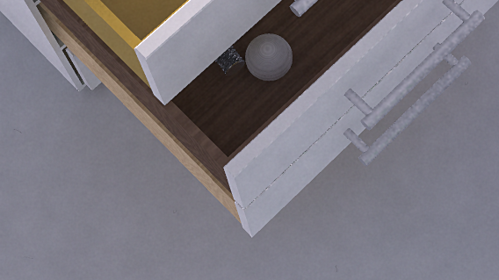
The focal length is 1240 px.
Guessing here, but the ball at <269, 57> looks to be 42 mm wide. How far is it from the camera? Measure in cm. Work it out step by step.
Actual size ~ 3.9 cm
Edge pixels: (245, 57), (292, 57)
Size in the image = 292 - 245 = 47 px
Depth = focal length * actual size / size in the image = 1240 * 3.9 / 47 = 102.9 cm
